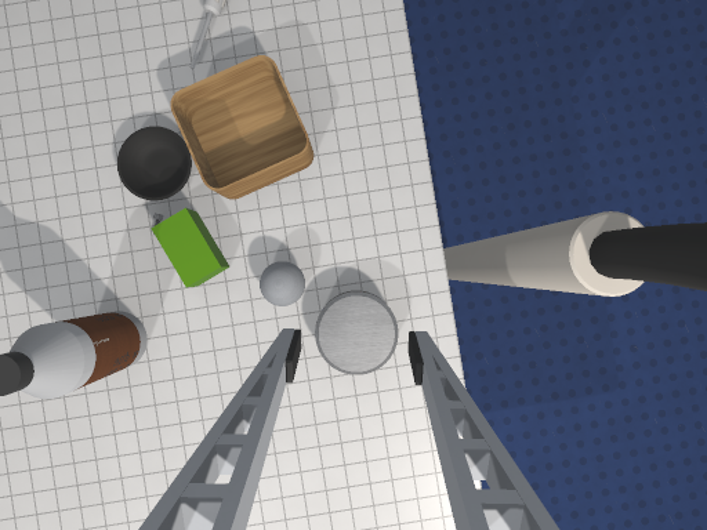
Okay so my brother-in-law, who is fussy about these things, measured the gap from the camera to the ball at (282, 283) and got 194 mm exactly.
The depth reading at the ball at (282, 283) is 194 mm.
